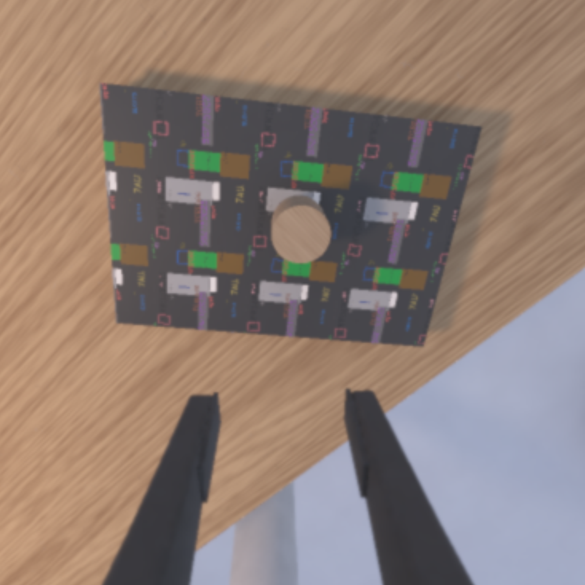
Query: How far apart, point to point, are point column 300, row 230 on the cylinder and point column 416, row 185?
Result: Approximately 7 cm.
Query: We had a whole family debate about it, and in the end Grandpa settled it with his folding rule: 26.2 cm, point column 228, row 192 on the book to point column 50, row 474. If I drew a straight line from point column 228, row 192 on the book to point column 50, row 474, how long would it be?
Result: 26.2 cm.
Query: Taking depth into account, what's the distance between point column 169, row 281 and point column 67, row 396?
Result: Approximately 12.7 cm.
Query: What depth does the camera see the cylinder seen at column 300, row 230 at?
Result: Approximately 20.7 cm.
